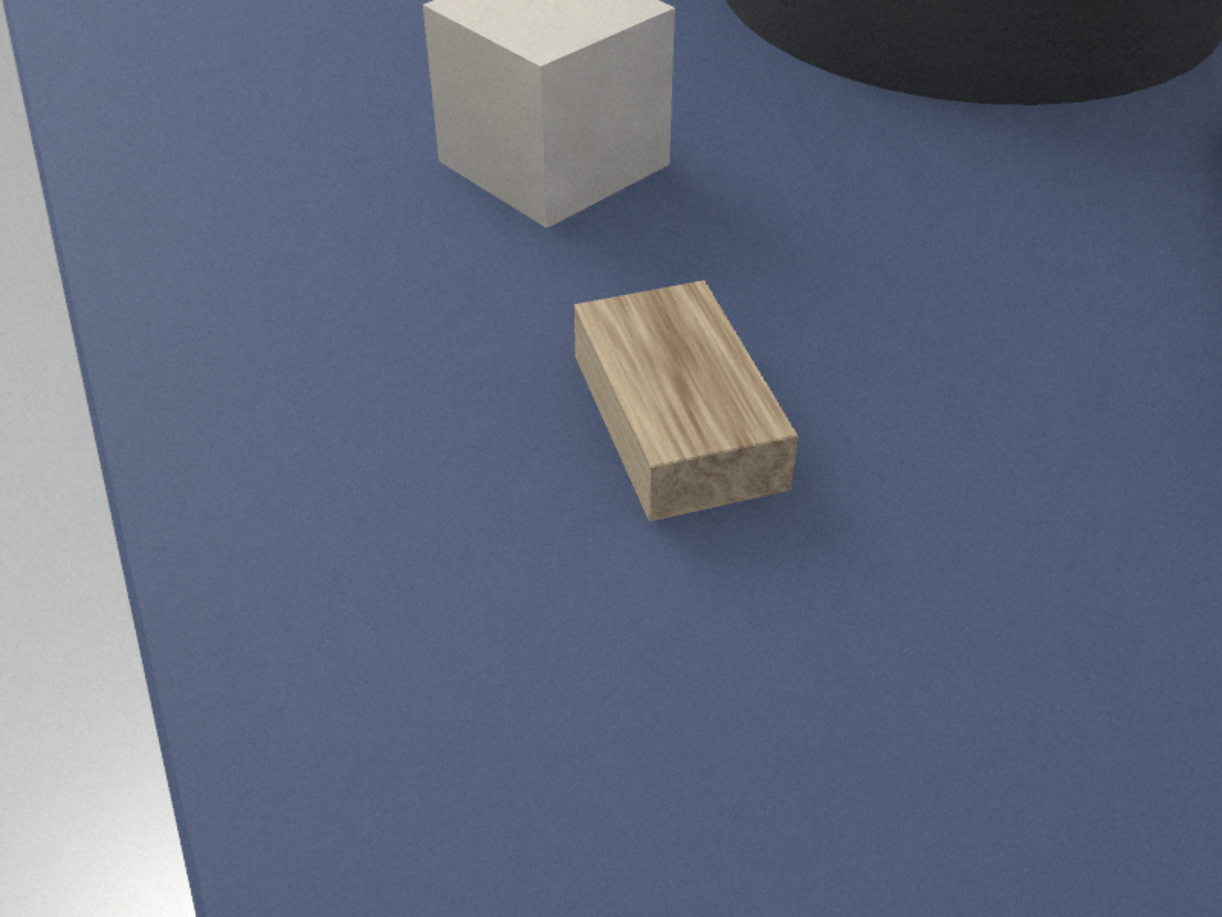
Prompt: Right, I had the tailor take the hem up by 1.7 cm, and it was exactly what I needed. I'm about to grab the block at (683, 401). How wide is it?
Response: 3.8 cm wide.

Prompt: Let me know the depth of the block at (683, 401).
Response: I'd estimate 30.6 cm.

